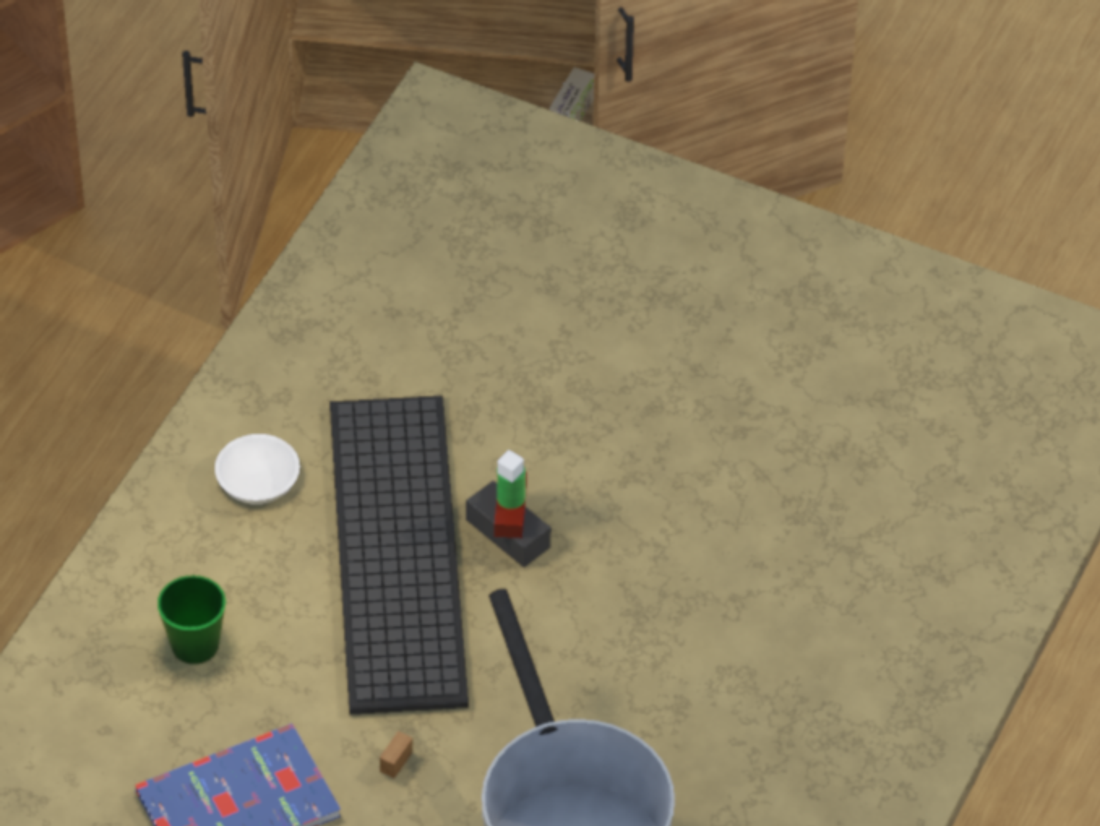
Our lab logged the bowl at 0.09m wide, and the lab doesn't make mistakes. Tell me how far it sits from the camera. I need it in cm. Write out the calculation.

Real size = 9.0 cm (as stated)
Opposite edges: (216, 468), (297, 468)
Apparent size = 297 - 216 = 81 px
Focal length: about 4560 px
Distance from the camera = focal length * real size / apparent size = 4560 * 9.0 / 81 = 506.7 cm
